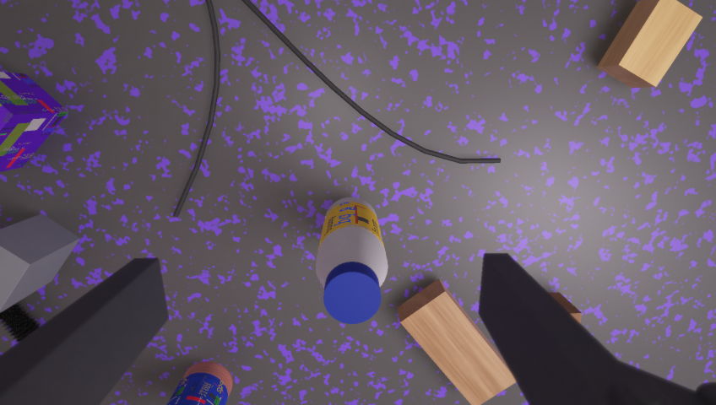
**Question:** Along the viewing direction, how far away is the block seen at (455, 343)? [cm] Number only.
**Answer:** 32.8

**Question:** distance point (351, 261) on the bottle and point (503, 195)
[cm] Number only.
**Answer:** 16.8

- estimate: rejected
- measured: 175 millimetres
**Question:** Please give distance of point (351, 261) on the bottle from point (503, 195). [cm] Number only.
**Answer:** 17.5

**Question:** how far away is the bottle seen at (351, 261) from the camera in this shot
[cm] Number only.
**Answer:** 22.1

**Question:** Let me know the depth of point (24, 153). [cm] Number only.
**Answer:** 30.2

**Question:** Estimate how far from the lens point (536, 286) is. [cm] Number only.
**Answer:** 9.9

